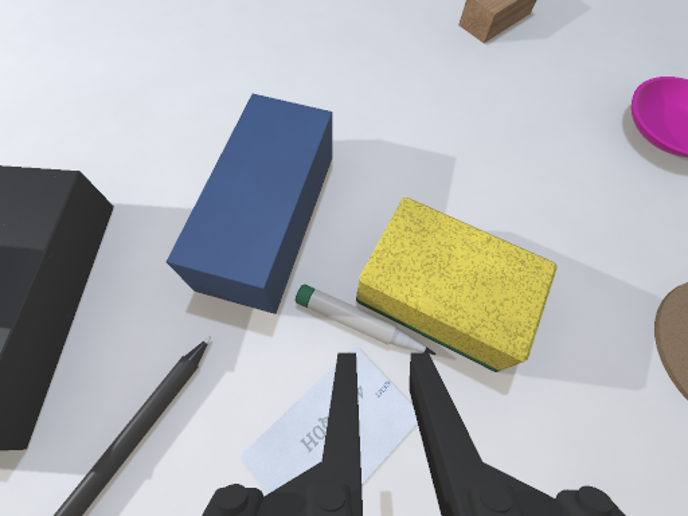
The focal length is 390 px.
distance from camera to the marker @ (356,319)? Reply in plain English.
The marker @ (356,319) sits about 22.8 centimeters away.
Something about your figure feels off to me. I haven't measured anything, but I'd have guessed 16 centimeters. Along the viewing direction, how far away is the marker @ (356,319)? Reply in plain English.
The depth is 22.8 centimeters.
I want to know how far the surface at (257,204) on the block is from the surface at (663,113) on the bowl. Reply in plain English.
That's roughly 32.7 centimeters.
